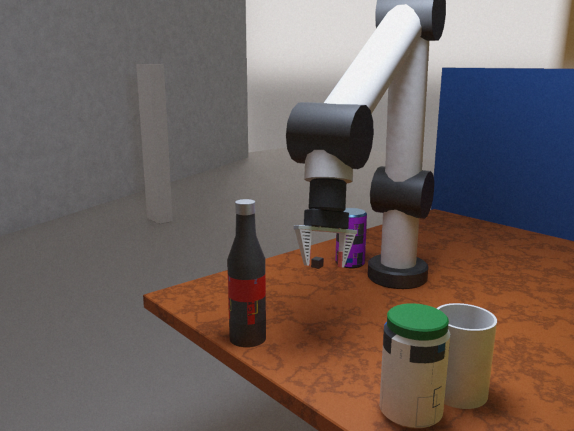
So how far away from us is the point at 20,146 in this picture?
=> 3408 millimetres.
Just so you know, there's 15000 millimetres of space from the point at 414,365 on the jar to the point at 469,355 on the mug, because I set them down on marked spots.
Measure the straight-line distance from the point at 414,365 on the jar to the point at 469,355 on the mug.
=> I think there's been a mix-up: it looks like 93 millimetres, not 15000 millimetres.
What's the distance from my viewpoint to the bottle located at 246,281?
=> 829 millimetres.
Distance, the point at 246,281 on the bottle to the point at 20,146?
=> 3089 millimetres.
